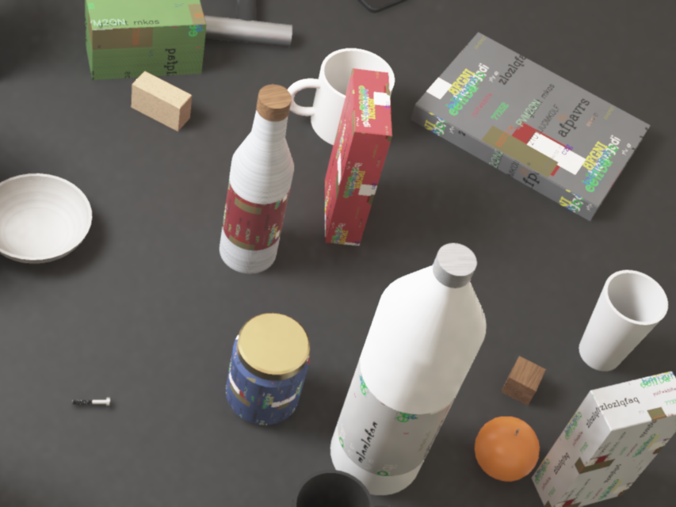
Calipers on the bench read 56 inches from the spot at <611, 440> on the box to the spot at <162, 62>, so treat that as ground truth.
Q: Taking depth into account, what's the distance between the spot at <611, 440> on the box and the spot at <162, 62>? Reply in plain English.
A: 56 inches
